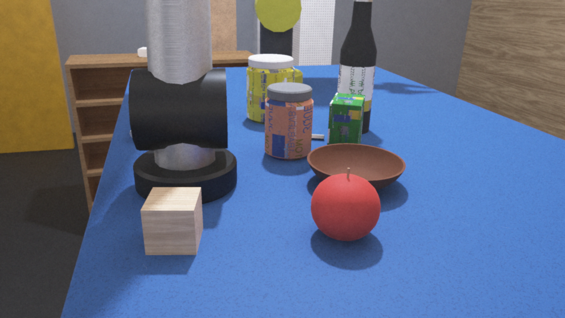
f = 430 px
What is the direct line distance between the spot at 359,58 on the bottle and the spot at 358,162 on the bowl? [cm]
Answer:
19.3 cm
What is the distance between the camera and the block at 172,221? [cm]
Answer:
38.8 cm
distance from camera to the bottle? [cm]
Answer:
68.9 cm
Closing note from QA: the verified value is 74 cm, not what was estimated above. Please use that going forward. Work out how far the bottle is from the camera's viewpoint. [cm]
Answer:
74 cm
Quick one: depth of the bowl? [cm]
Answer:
63.6 cm
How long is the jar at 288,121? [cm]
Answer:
12 cm
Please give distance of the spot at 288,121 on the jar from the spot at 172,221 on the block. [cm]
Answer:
27.4 cm
